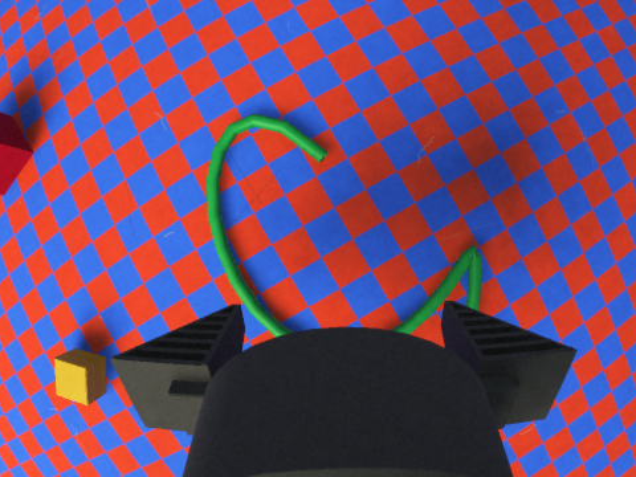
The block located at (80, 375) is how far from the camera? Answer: The block located at (80, 375) sits about 18 cm away.
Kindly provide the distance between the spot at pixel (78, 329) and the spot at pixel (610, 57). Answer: My estimate is 34.1 cm.
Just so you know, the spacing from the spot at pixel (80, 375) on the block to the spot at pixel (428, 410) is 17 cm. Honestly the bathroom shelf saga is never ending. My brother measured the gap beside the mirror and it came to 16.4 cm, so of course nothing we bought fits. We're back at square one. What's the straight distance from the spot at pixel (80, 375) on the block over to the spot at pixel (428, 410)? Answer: No need to estimate: it's 17 cm.
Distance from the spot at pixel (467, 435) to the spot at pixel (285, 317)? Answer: It comes to 12.5 cm.
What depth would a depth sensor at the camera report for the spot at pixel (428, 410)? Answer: The depth is 6.5 cm.
